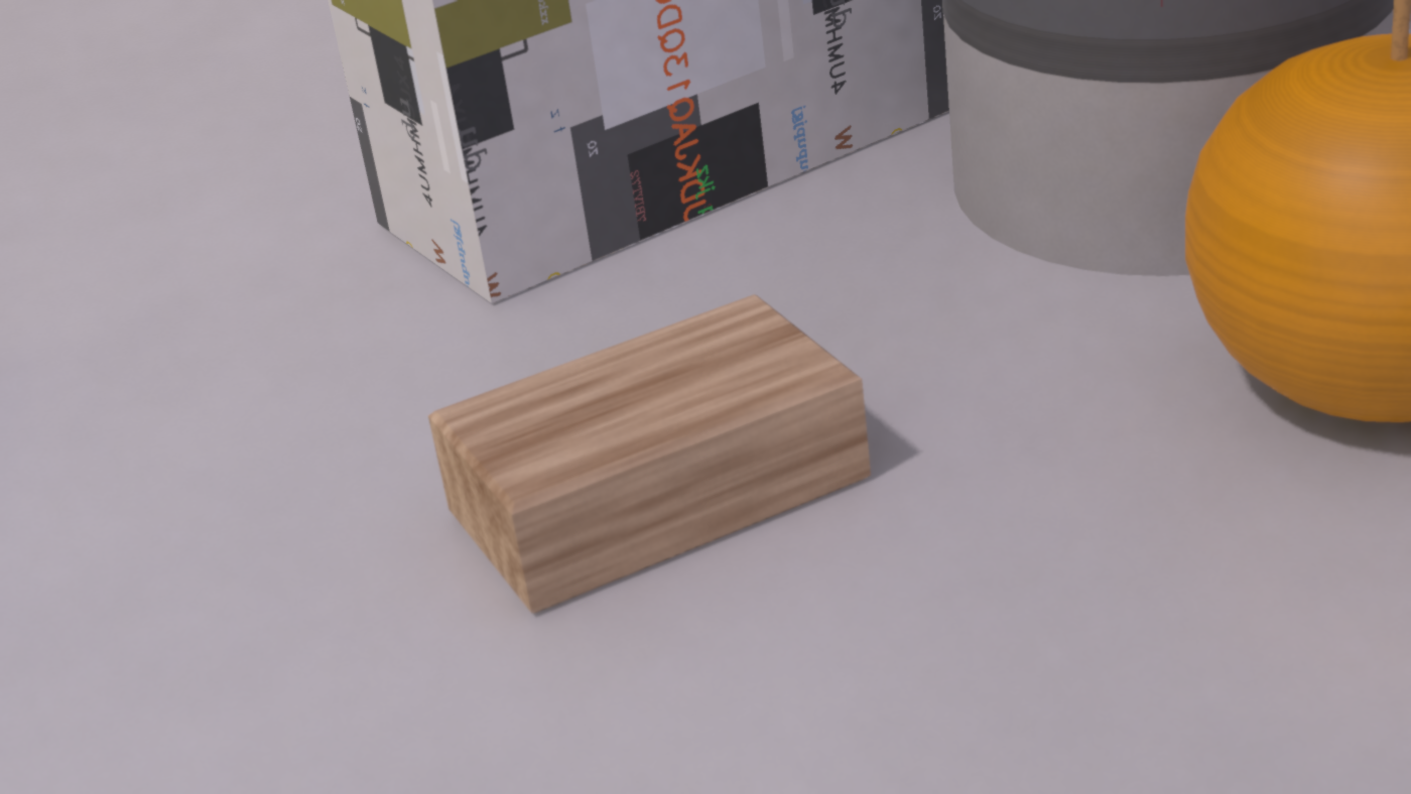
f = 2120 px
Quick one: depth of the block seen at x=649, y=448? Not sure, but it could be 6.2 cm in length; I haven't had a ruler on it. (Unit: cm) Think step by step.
Real size ≈ 7.0 cm
Opposite edges: (458, 521), (857, 376)
Apparent size = √((857 − 458)² + (521 − 376)²) = 425 px
Distance from the camera = focal length × real size / apparent size = 2120 × 7.0 / 425 = 34.9 cm
